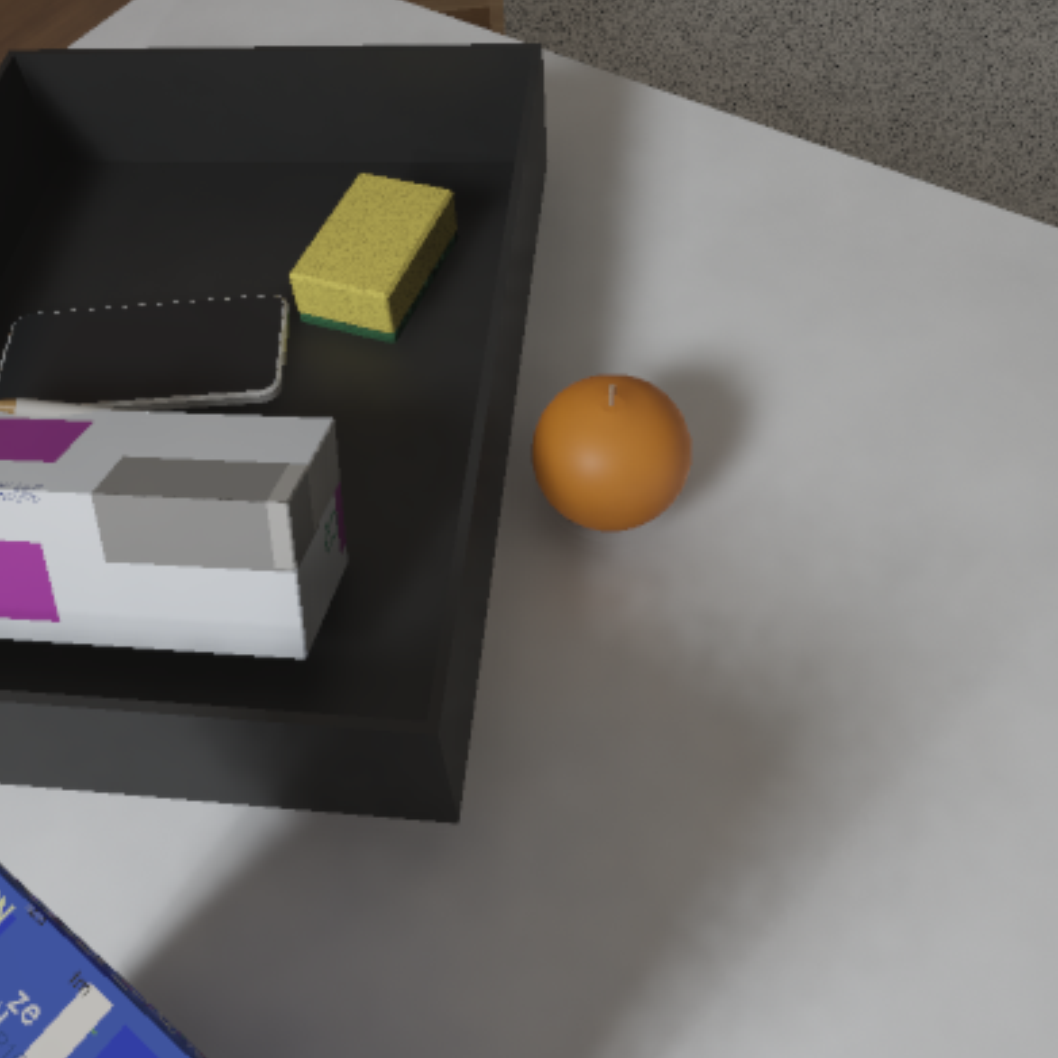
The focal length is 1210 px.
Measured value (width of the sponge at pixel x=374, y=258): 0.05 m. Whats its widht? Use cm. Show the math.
Actual size: about 5.0 cm (from the question)
Answer: 5.0 cm
